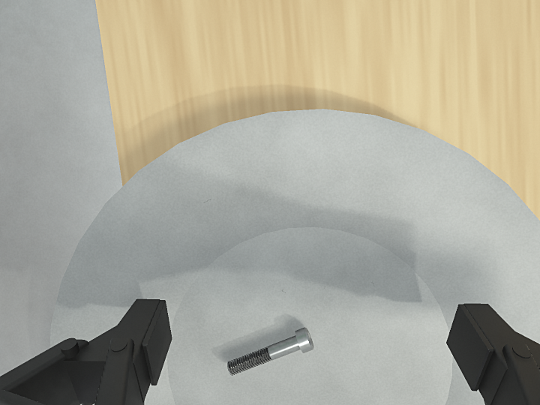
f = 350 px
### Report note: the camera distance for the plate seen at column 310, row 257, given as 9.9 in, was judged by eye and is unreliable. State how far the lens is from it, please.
~5.7 in

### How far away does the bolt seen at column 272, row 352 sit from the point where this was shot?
~5.7 in

